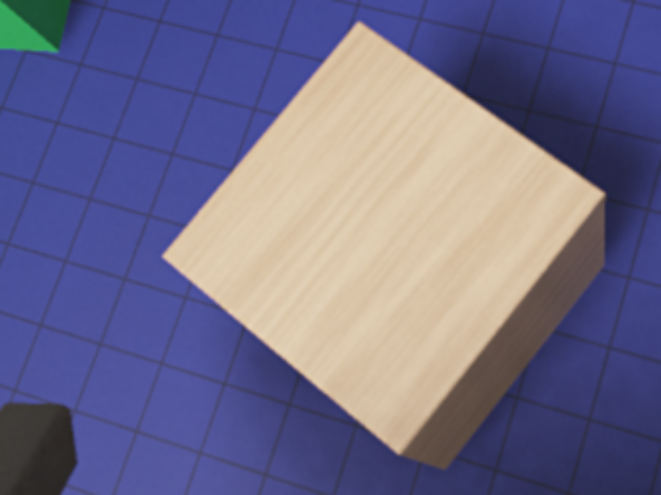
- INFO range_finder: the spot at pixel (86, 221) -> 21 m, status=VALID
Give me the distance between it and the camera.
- That 21 m doesn't fit this picture. I'd estimate 21.3 cm.
